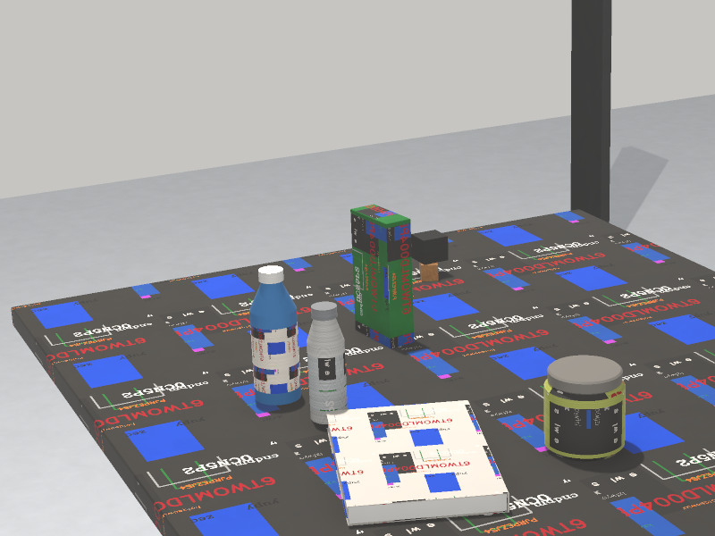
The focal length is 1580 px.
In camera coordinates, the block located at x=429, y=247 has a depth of 7.6 ft.
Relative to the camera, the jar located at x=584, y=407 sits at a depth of 5.6 ft.
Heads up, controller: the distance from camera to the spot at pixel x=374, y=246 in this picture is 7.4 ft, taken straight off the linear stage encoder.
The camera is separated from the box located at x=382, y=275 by 7.4 ft.
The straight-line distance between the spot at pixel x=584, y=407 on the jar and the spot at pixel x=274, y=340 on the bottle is 1.4 ft.
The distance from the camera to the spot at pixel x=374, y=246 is 7.4 ft.
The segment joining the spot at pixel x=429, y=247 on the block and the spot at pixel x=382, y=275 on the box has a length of 1 ft.
